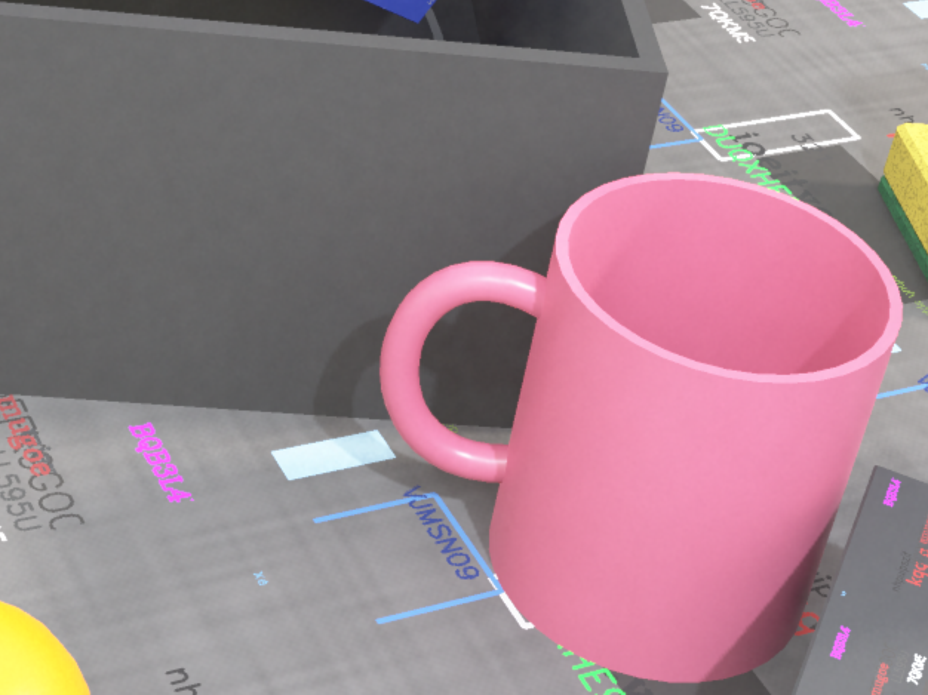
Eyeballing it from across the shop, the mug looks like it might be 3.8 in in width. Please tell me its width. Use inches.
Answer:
4.6 in
